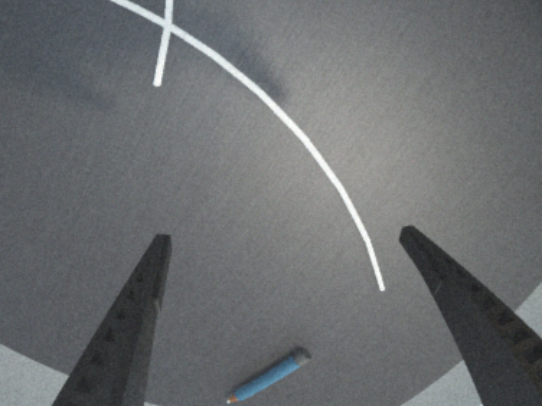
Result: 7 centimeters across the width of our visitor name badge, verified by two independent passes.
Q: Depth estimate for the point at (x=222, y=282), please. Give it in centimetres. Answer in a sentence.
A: The camera sees the point at (x=222, y=282) at a depth of 27 centimeters.
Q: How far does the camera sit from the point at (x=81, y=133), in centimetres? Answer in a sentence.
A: Relative to the camera, the point at (x=81, y=133) sits at a depth of 19 centimeters.
